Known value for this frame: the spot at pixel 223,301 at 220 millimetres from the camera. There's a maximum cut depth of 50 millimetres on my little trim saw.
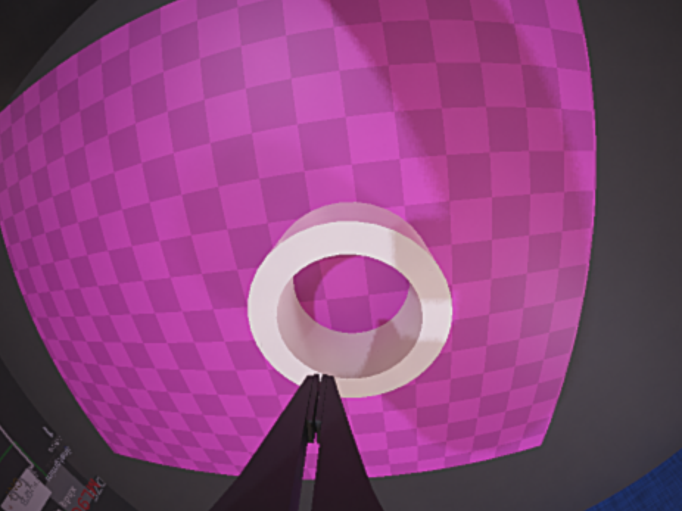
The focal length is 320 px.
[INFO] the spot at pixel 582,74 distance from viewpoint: 150 millimetres.
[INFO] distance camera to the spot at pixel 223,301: 220 millimetres.
